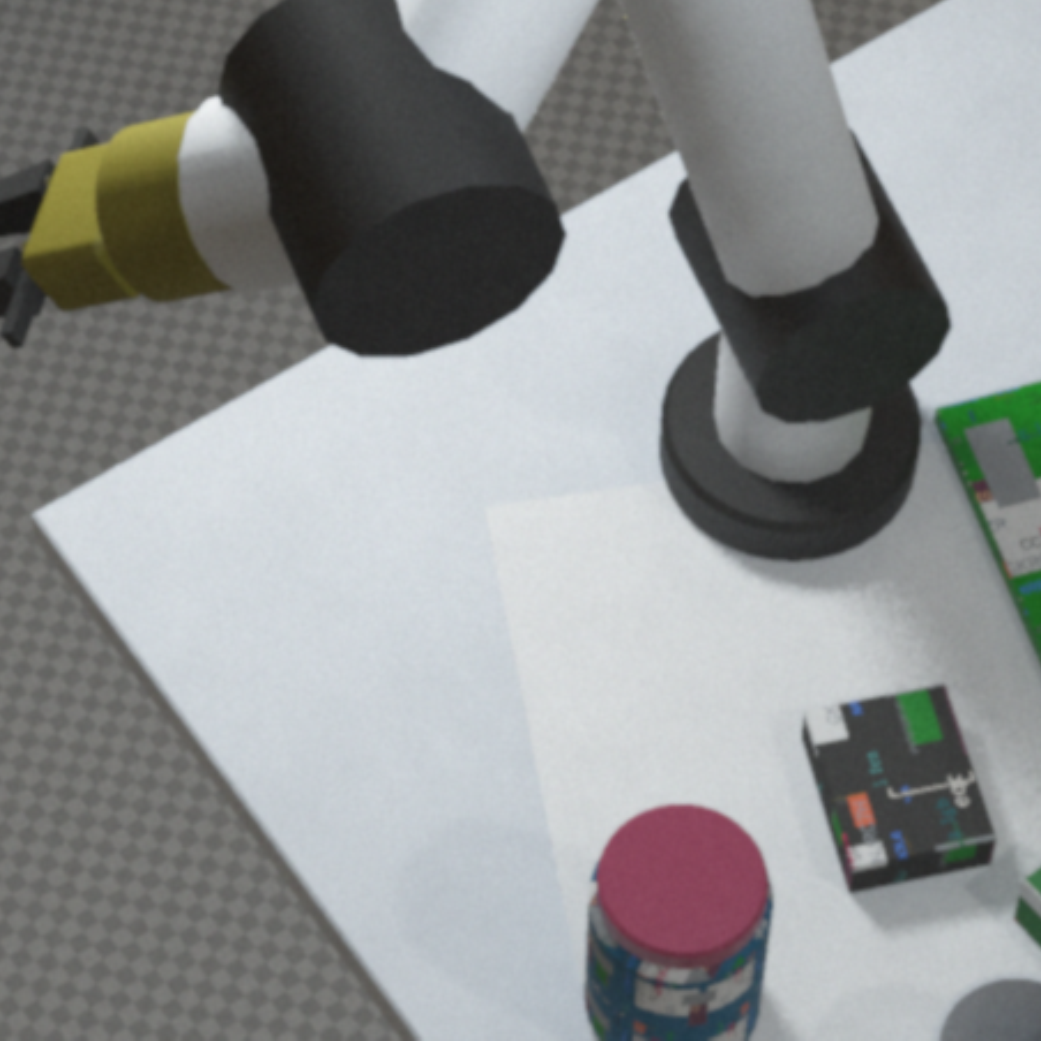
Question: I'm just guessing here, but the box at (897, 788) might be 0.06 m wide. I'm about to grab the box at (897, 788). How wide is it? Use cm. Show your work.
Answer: Depth ≈ 188.4 cm
Endpoints: (823, 810), (970, 765)
Span in the image = √((970 − 823)² + (810 − 765)²) = 154 px
Focal length ≈ 3970 px
Real span = depth × span in the image / focal length = 188.4 × 154 / 3970 = 7.3 cm
